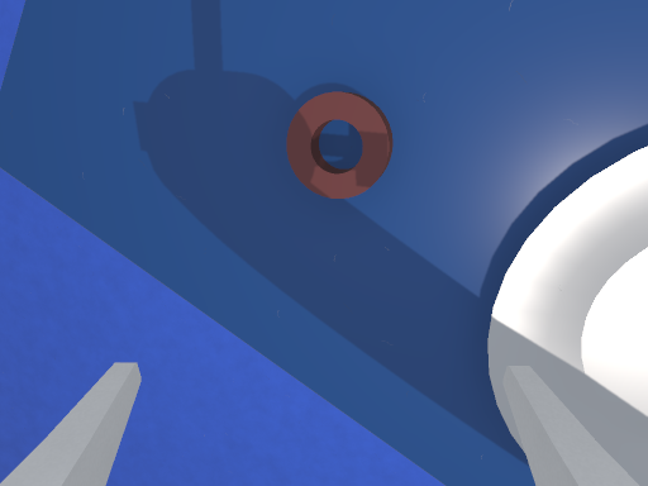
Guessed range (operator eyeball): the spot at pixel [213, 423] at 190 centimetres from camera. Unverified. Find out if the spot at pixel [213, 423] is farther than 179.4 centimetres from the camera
no
